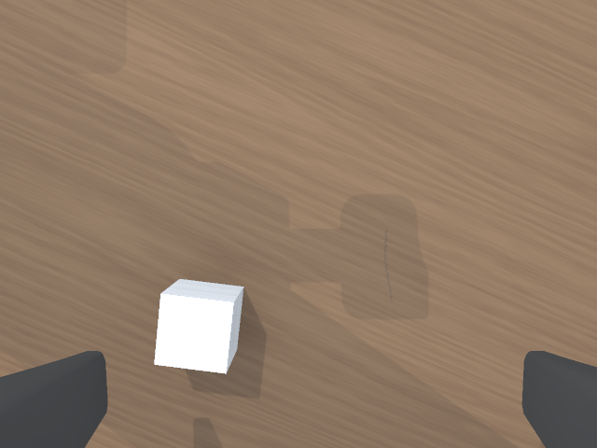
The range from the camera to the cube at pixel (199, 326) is 167 mm.
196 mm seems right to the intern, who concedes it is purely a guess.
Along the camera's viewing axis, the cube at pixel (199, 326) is 167 mm out.
